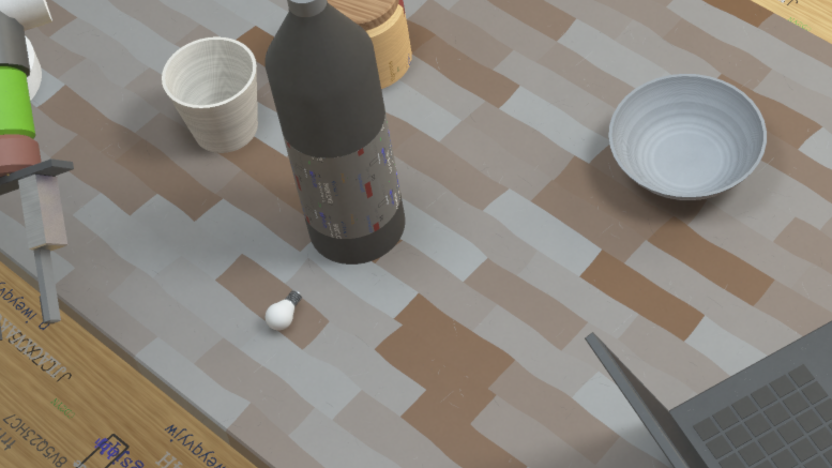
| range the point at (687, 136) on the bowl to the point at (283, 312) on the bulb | 0.41 metres. |
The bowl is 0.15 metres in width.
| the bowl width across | 0.15 metres. |
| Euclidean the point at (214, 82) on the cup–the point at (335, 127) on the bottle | 0.31 metres. |
